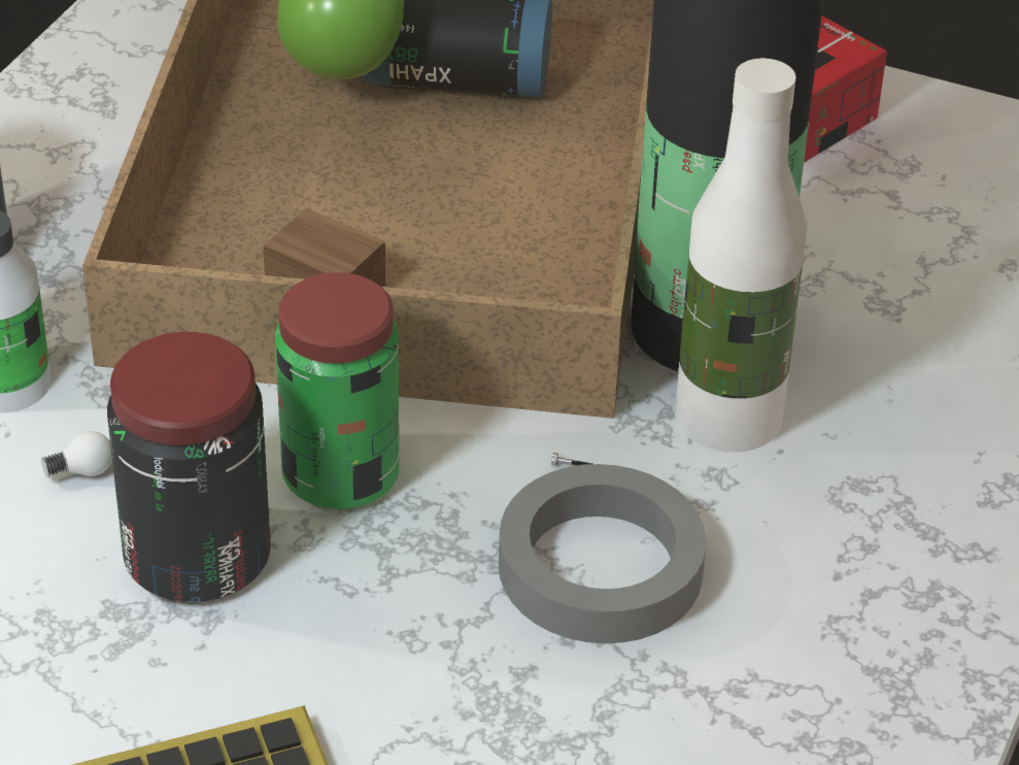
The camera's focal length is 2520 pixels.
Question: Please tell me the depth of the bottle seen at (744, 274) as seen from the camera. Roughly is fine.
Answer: ~1.3 m

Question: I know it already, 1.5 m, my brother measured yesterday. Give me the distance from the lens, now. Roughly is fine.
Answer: 1.5 m

